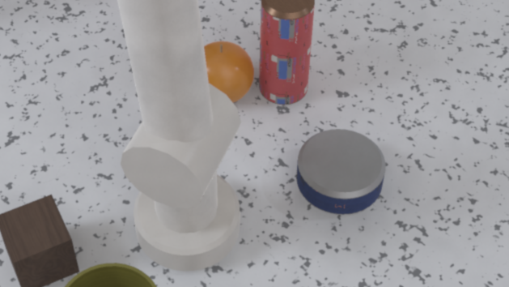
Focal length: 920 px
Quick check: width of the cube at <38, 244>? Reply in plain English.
Maybe 0.055 meters.
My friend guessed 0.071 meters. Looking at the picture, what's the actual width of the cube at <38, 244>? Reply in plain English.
That'd be about 0.055 meters.
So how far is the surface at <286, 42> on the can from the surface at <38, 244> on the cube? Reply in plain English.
My estimate is 0.311 meters.
